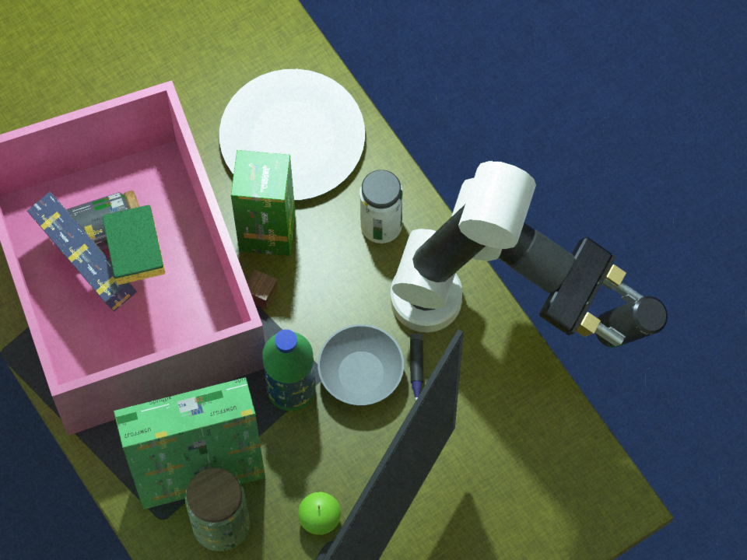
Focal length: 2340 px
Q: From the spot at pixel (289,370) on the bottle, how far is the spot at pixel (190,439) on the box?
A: 0.2 m
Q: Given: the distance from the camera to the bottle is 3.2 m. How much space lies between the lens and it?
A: 3.2 m
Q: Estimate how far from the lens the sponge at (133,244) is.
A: 3.3 m
